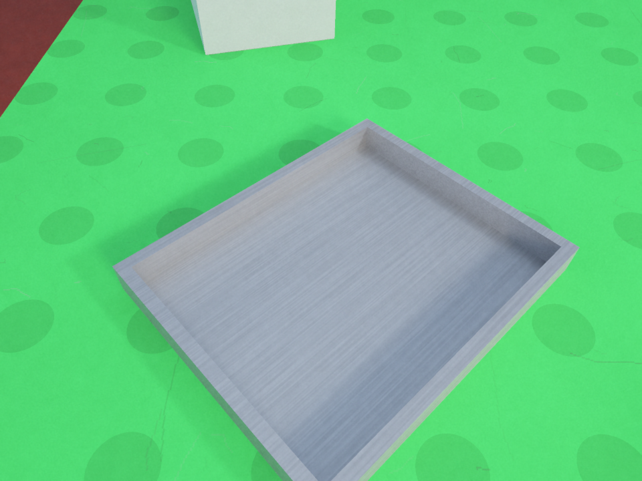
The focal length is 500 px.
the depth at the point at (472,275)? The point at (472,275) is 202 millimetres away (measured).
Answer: 202 millimetres.
